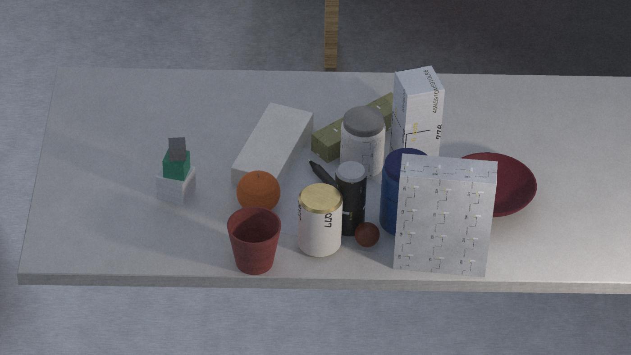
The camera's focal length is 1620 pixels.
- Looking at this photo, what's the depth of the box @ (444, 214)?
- 2.62m
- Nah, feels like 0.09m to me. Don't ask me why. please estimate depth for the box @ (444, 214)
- 2.62m
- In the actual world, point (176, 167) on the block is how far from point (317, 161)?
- 0.28m
